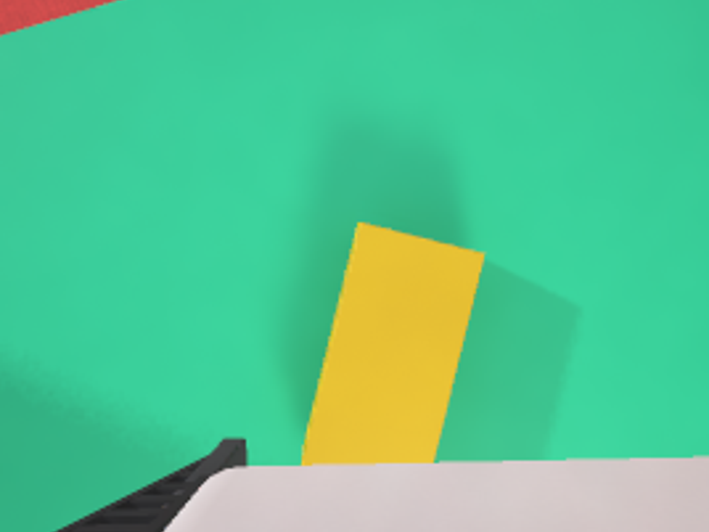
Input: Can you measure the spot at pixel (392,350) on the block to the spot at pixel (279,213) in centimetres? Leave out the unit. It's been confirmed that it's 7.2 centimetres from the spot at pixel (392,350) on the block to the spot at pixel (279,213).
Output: 7.2
